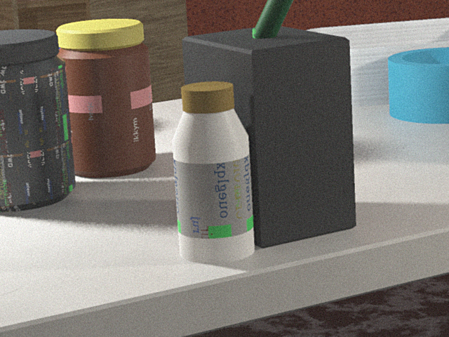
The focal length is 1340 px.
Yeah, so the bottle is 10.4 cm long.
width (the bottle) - 4.3 cm
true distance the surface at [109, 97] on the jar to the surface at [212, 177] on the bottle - 23 cm
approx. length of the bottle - 10.4 cm
